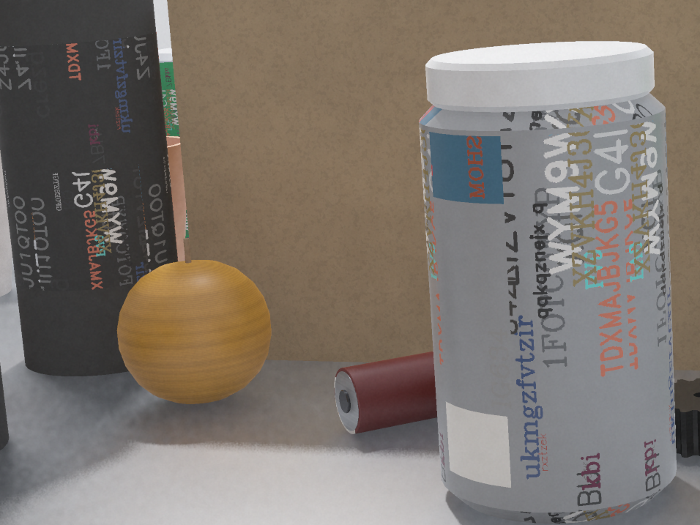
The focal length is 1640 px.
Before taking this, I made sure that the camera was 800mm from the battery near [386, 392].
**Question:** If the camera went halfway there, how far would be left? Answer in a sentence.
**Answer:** It works out to 400mm.

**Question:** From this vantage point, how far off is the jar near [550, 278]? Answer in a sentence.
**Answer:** Seen from the camera, the jar near [550, 278] lies at a depth of 645mm.

